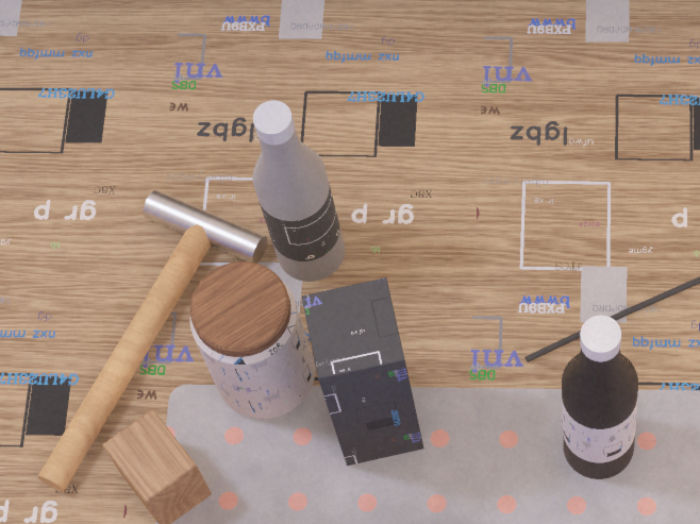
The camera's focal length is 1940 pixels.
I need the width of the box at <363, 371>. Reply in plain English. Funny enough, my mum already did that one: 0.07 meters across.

The span of the box at <363, 371> from edge to edge is 0.07 meters.

